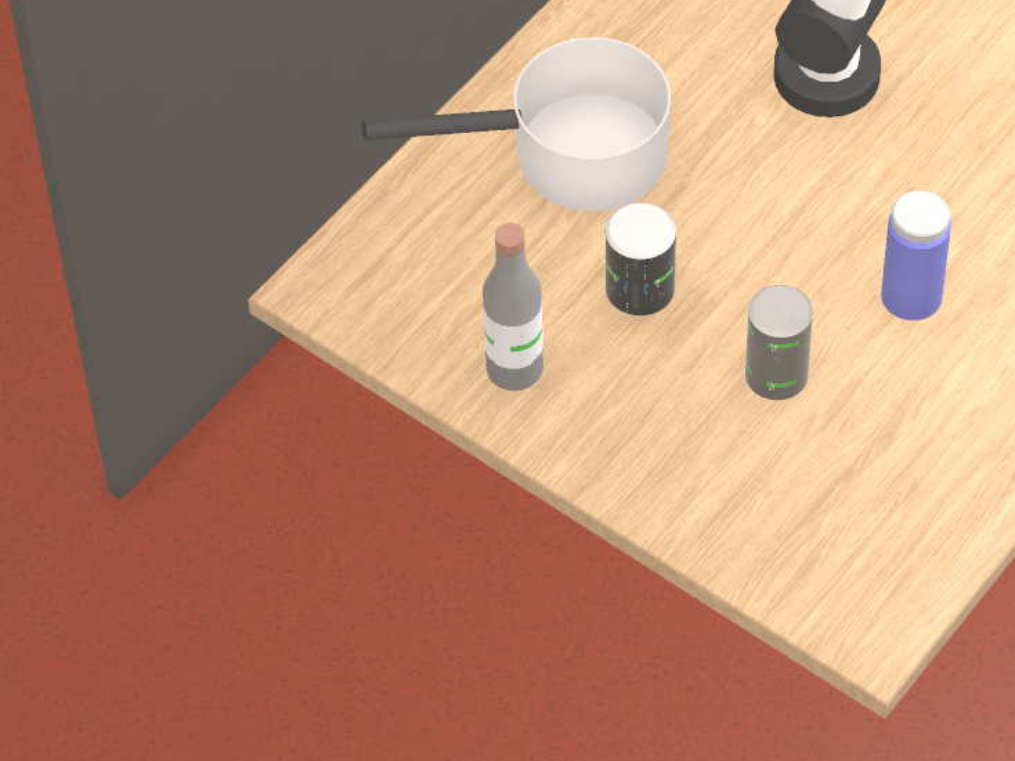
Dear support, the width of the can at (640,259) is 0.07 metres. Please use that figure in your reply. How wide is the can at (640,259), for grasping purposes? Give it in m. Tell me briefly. According to the information above, 0.07 metres.
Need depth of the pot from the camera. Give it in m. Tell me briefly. The camera is 3.87 metres from the pot.
